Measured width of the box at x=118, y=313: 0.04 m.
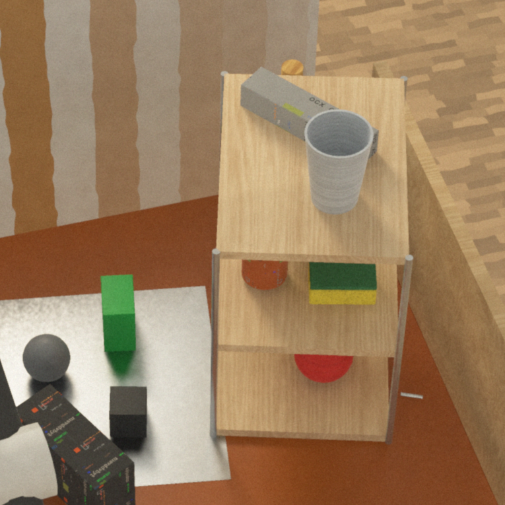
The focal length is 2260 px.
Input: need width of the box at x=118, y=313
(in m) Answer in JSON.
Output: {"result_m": 0.04}
